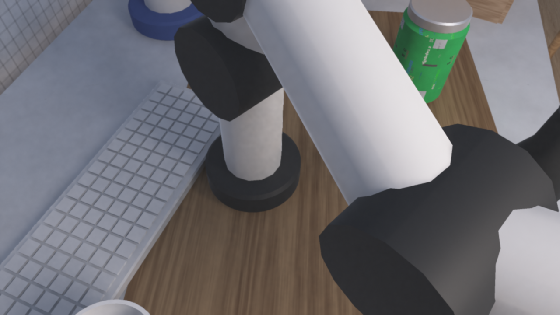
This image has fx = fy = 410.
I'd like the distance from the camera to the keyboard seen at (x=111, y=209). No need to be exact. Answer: 18 inches
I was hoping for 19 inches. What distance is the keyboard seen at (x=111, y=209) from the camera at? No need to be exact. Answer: 18 inches
